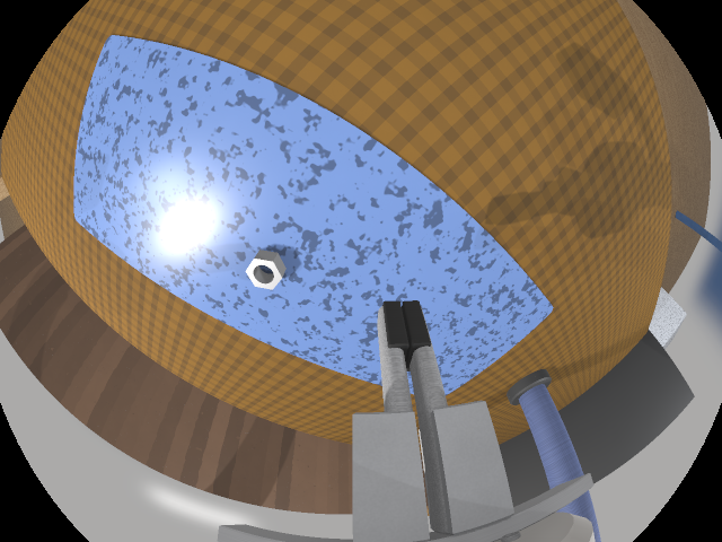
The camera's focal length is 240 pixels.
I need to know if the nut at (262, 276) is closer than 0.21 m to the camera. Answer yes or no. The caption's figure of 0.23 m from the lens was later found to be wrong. yes
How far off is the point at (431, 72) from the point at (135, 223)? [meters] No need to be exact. 0.27 m
